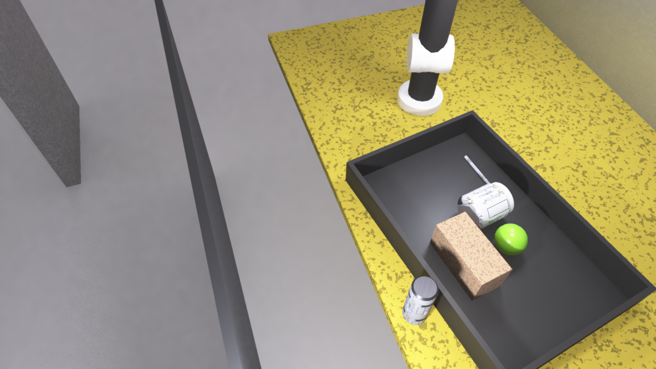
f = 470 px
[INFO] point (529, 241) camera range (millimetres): 1113
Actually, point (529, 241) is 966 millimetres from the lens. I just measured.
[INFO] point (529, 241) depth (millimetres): 966
